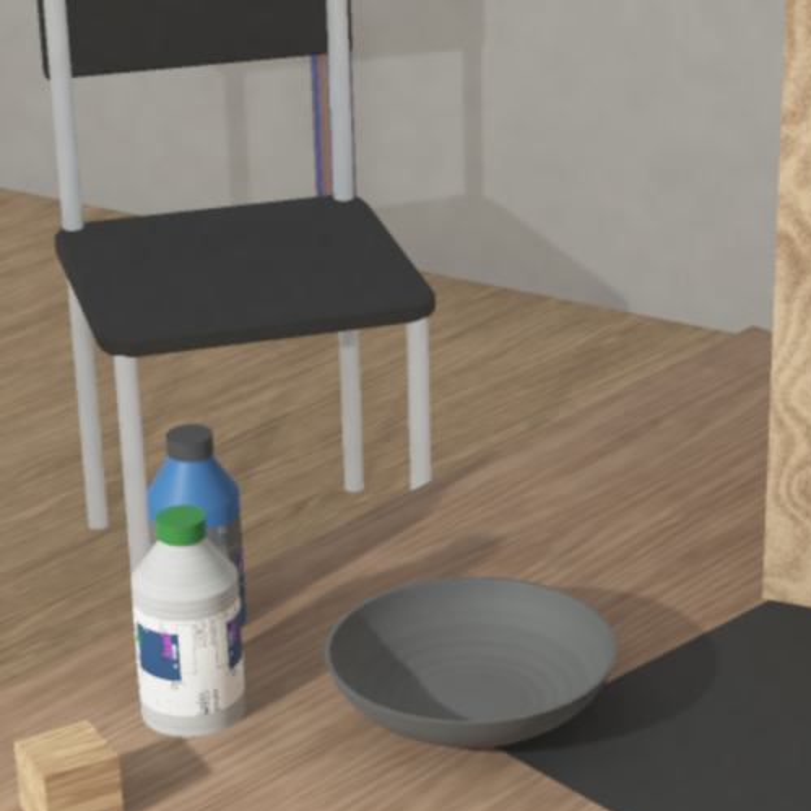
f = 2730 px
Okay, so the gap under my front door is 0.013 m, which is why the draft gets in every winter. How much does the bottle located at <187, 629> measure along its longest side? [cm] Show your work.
Distance ~ 167.6 cm
Edges: (179, 505), (195, 736)
Apparent size = sqrt((195 - 179)**2 + (736 - 505)**2) = 232 px
Physical size = distance * apparent size / focal length = 167.6 * 232 / 2730 = 14.2 cm
